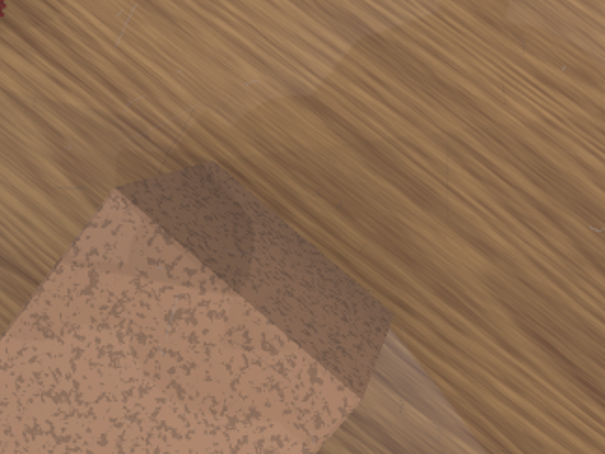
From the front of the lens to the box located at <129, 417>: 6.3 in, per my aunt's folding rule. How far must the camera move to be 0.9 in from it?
5.4 in

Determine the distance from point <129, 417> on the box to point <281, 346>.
1.2 in

